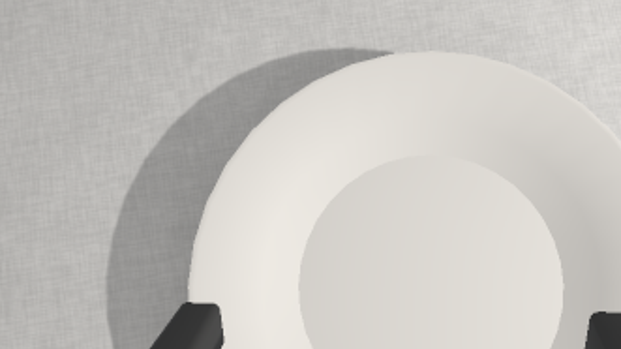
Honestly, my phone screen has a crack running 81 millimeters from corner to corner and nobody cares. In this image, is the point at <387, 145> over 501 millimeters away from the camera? no
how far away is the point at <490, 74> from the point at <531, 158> roughly 51 millimeters
